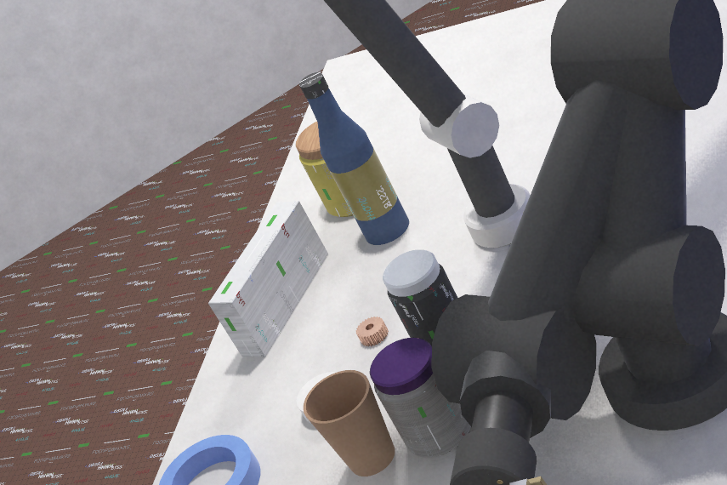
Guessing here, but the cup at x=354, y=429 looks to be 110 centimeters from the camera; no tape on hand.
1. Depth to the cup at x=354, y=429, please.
125.3 centimeters
